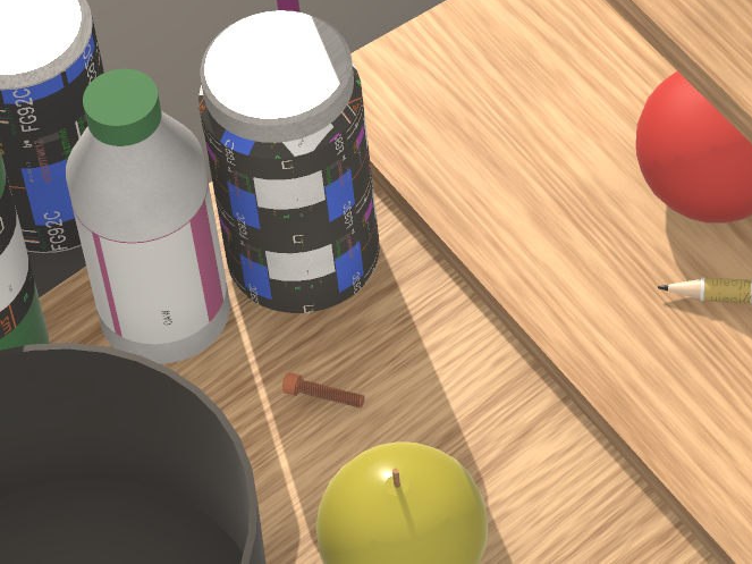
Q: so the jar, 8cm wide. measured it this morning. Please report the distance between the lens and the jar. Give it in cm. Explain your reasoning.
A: Actual size = 8.0 cm (from the question)
Opposite edges: (209, 171), (367, 152)
Apparent size = √((367 − 209)² + (171 − 152)²) = 159 px
Focal length ≈ 3040 px
Distance from the camera = focal length × actual size / apparent size = 3040 × 8.0 / 159 = 153.0 cm
